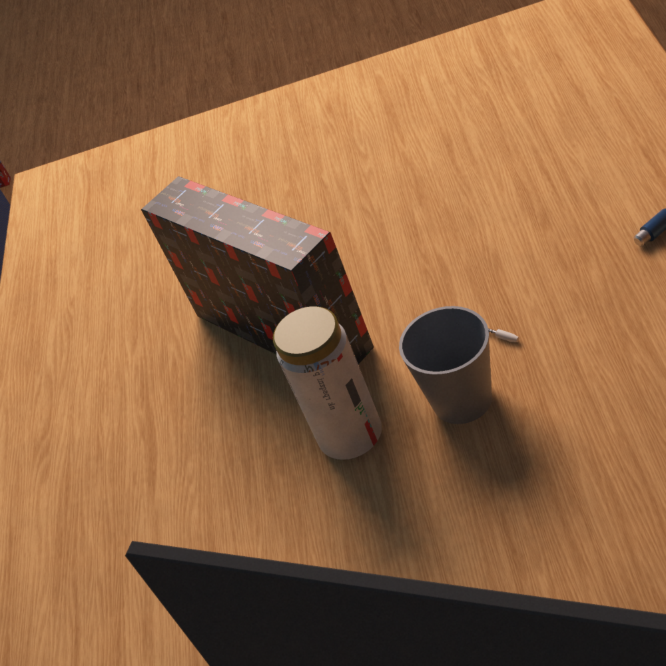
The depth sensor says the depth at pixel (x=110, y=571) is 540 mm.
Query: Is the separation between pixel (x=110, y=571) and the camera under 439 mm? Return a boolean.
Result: False
